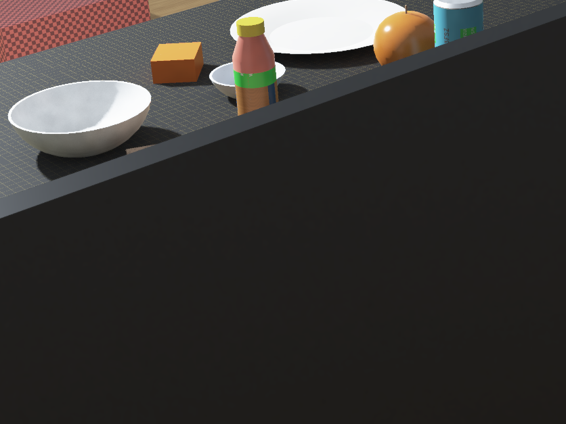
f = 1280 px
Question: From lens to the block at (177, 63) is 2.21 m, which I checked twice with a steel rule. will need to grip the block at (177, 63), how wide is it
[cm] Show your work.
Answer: Depth = 221.0 cm (as stated)
Endpoints: (151, 64), (202, 61)
Size in the image = sqrt((202 - 151)**2 + (64 - 61)**2) = 51 px
Physical size = depth * size in the image / focal length = 221.0 * 51 / 1280 = 8.8 cm
